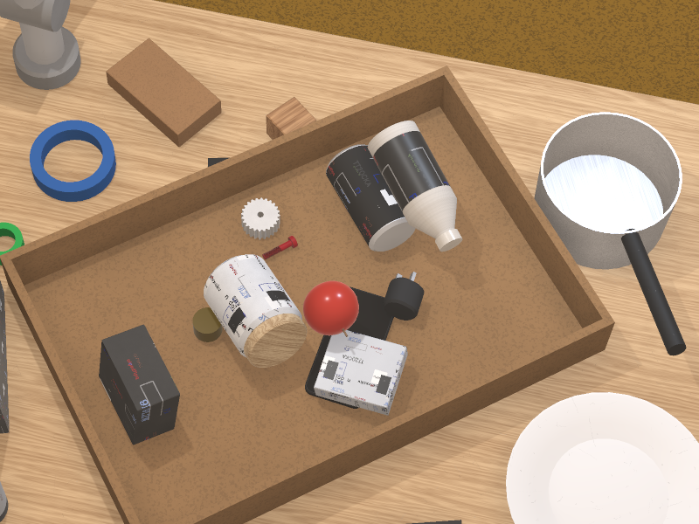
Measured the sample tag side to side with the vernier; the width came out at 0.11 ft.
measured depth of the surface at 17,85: 7.4 ft
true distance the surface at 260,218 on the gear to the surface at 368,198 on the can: 0.4 ft
